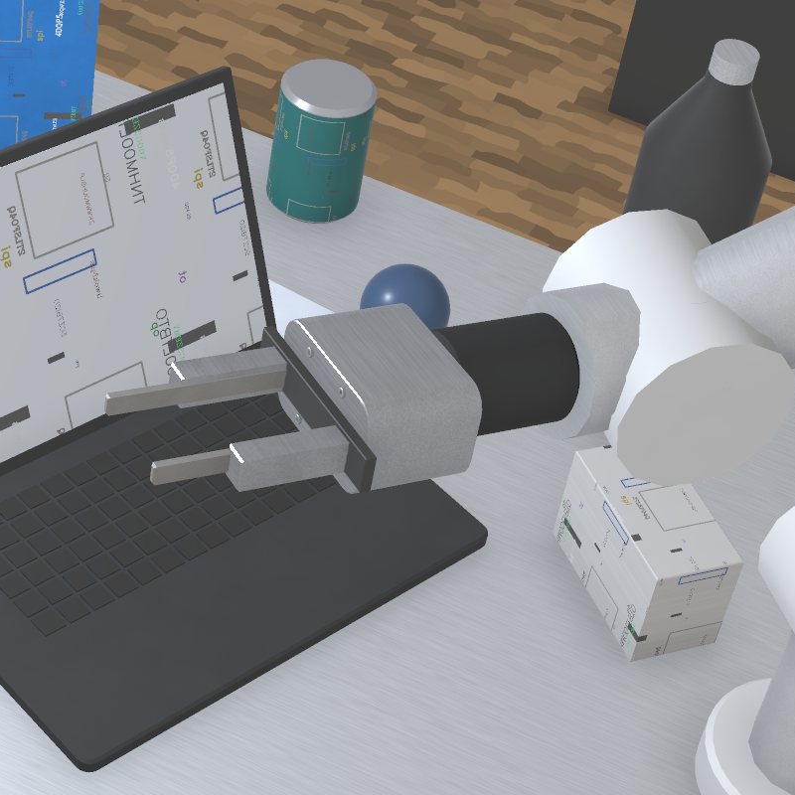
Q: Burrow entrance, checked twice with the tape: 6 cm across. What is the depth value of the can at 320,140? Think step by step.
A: Real size ≈ 12.7 cm
Edges: (306, 222), (333, 60)
Size in pixels = √((333 − 306)² + (222 − 60)²) = 164 px
Focal length ≈ 2280 px
Depth = focal length × real size / size in pixels = 2280 × 12.7 / 164 = 176.6 cm
